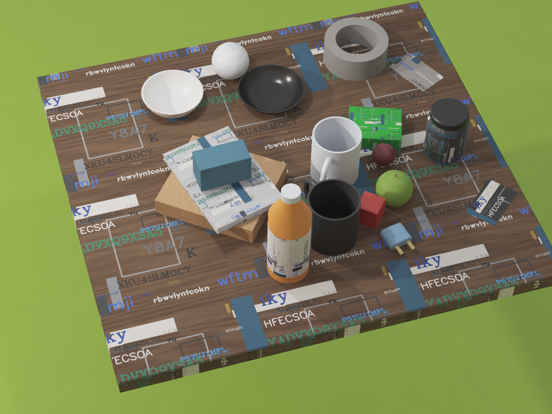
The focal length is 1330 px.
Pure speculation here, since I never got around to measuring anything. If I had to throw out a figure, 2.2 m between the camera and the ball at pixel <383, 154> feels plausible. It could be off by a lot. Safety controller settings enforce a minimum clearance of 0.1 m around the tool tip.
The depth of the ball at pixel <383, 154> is 2.23 m.
